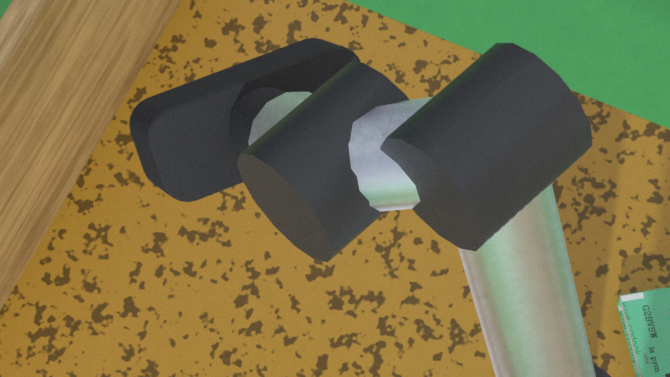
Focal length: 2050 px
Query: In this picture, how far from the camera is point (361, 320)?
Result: Estimated at 1.451 meters.
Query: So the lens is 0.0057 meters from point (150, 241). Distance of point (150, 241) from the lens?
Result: It looks closer to 1.478 meters, so I'd double-check that 0.0057 meters.
